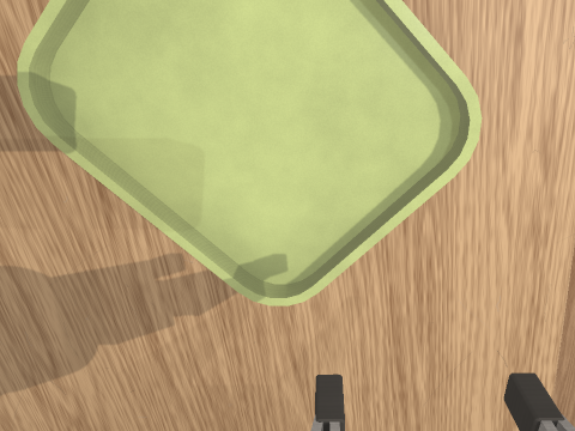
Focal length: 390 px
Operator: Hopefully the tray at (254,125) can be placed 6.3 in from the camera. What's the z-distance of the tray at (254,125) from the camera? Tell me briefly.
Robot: Depth: 8.4 in.
